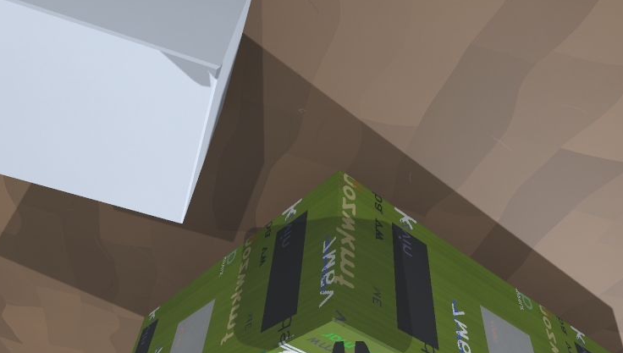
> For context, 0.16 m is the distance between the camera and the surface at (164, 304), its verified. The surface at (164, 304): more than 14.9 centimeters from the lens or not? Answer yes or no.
Yes
